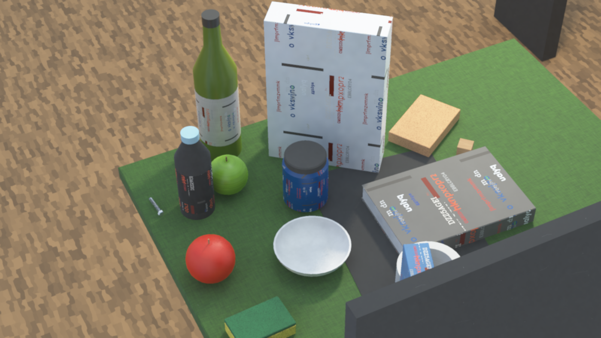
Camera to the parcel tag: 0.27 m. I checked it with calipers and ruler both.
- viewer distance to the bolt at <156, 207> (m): 1.81
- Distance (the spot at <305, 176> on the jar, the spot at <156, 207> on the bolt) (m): 0.27
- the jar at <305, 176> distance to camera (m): 1.74
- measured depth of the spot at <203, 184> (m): 1.74
